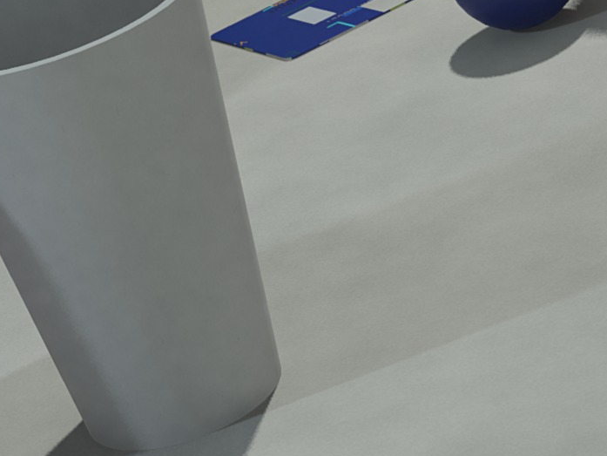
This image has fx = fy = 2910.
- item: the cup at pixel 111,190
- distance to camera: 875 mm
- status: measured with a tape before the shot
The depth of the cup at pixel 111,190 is 875 mm.
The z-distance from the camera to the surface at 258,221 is 1069 mm.
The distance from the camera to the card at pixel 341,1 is 1271 mm.
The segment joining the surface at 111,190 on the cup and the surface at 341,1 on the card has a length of 413 mm.
